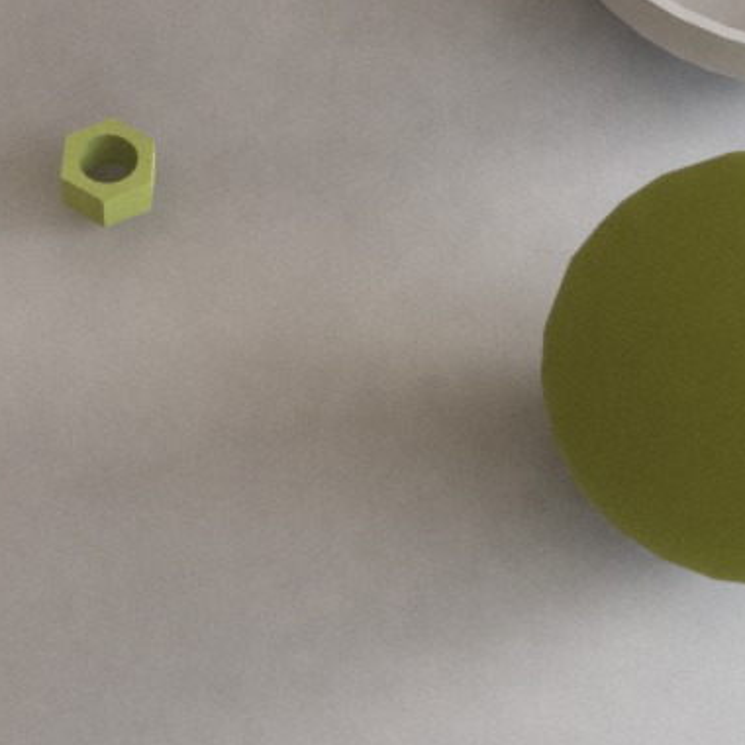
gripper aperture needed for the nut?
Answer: 20 millimetres.
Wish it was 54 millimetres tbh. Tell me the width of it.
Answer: 20 millimetres.
